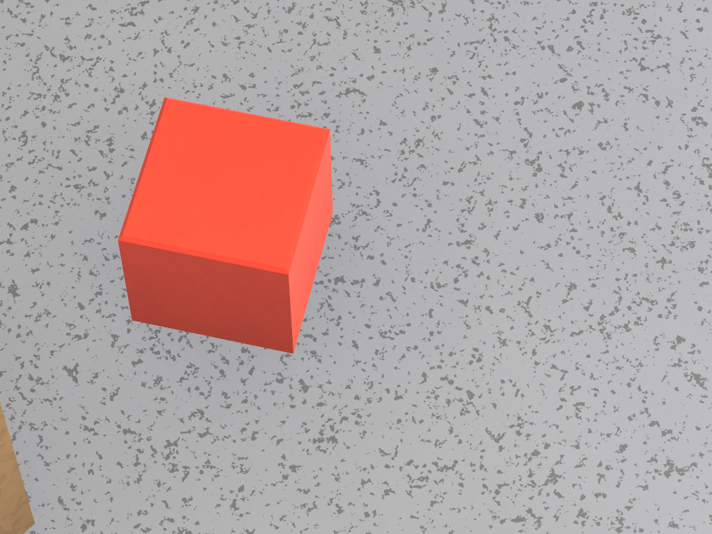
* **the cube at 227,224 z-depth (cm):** 47.6
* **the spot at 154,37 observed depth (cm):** 53.7
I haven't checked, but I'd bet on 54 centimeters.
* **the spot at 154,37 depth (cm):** 53.7
